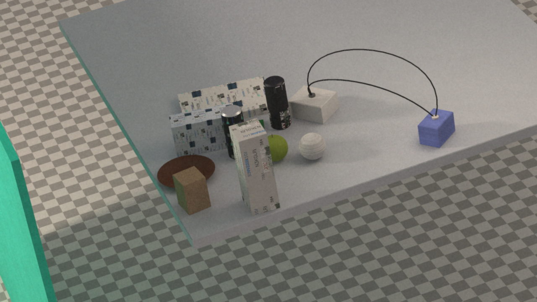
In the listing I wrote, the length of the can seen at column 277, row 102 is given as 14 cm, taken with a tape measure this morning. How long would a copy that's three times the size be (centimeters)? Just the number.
42

